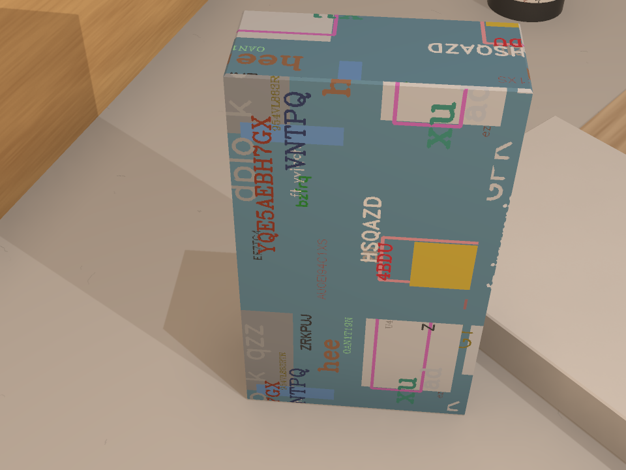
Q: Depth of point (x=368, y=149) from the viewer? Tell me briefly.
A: The distance between the lens and point (x=368, y=149) is 272 millimeters.
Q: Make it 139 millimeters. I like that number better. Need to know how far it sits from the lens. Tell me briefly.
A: The distance from the camera to point (x=368, y=149) is 272 millimeters.
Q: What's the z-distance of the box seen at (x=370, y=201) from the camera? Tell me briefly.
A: Seen from the camera, the box seen at (x=370, y=201) lies at a depth of 287 millimeters.
